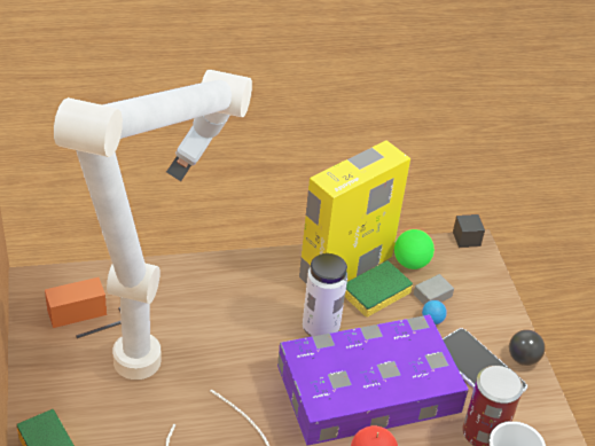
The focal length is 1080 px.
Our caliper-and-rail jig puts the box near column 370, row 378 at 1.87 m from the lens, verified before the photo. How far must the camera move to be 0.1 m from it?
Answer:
1.77 m
